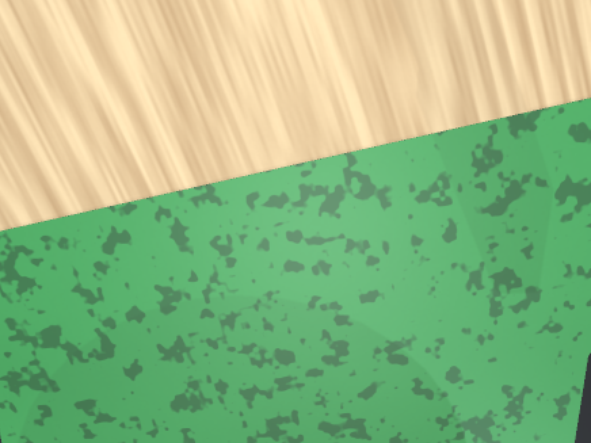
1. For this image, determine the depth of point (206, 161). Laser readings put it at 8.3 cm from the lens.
8.3 cm
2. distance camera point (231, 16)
7.5 cm
